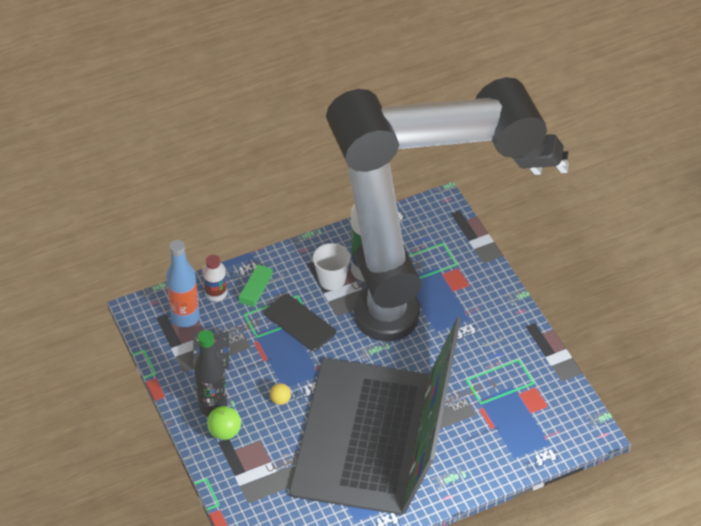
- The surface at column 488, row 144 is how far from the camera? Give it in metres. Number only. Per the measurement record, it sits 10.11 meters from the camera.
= 10.11
